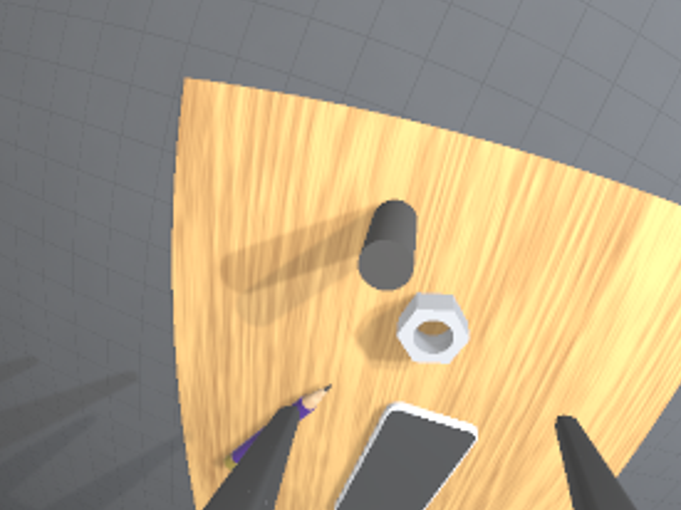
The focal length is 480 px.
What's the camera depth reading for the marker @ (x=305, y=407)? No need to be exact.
Roughly 0.33 m
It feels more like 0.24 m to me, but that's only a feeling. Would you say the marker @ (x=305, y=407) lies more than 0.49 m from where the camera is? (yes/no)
No
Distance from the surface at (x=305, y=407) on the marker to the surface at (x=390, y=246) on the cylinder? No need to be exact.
Roughly 0.17 m
